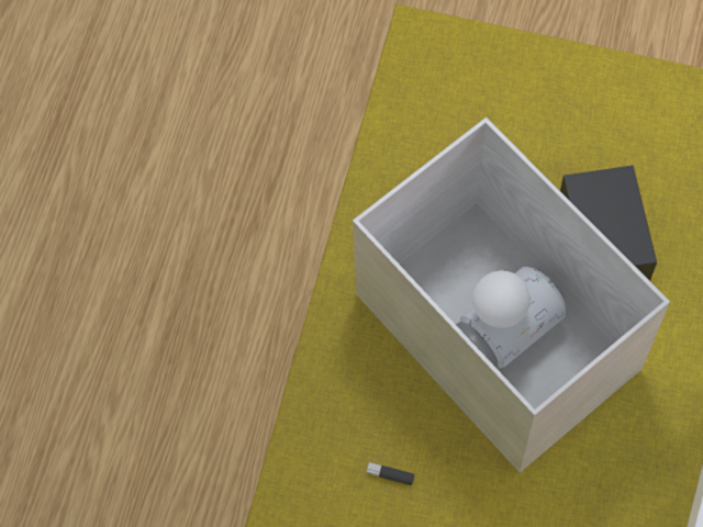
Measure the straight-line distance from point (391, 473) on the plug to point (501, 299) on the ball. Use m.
0.25
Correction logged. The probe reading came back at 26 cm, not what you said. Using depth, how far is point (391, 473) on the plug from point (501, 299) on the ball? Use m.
0.26
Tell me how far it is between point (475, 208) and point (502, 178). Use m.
0.14
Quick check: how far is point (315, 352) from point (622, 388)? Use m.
0.39
